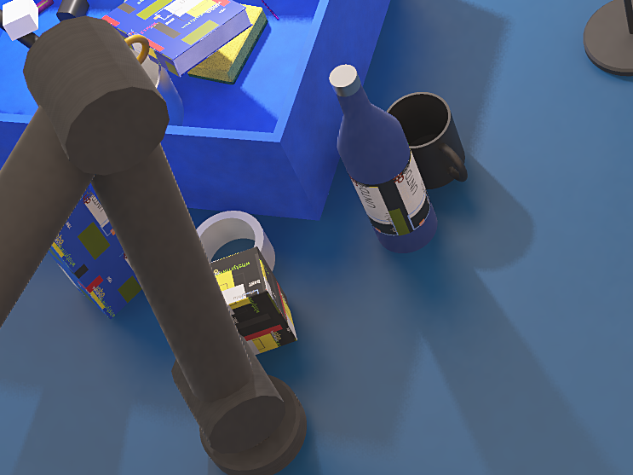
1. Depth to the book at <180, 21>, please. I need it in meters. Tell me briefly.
The depth at the book at <180, 21> is 1.93 m.
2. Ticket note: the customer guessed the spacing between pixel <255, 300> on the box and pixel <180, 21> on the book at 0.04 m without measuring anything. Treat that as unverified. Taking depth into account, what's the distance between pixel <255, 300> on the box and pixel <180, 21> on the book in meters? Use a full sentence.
The vector from pixel <255, 300> on the box to pixel <180, 21> on the book has a length of 0.43 m.
